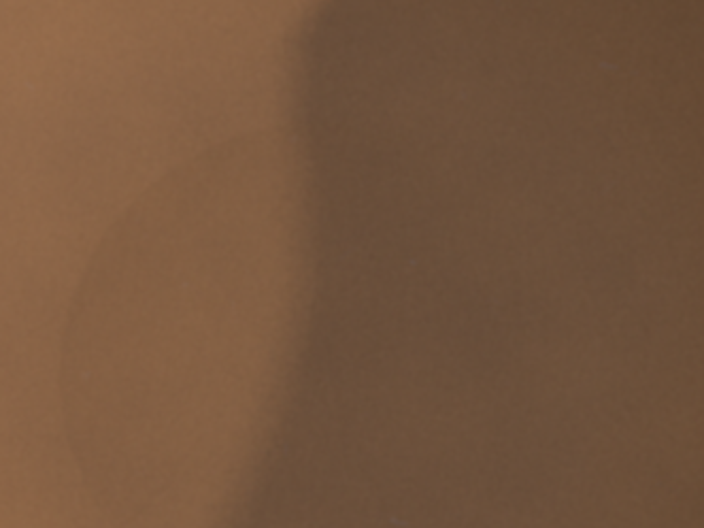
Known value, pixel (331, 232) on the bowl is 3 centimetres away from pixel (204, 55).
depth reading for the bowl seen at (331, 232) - 66 centimetres
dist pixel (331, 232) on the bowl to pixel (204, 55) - 3 centimetres
